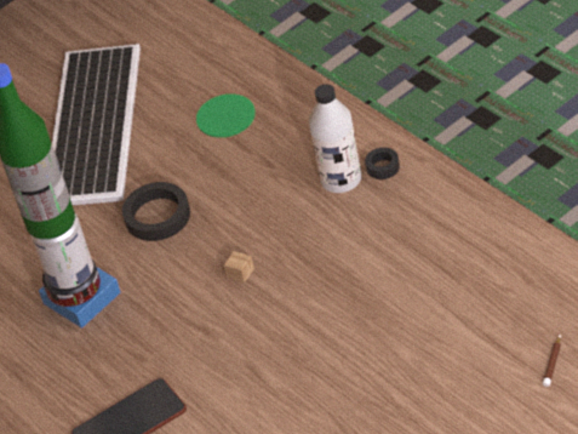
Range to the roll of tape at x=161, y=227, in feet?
Approx. 10.2 feet
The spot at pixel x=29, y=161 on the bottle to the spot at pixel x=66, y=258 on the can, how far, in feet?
Approx. 0.7 feet
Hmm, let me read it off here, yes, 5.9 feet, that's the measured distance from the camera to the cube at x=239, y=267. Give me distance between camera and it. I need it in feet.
5.9 feet
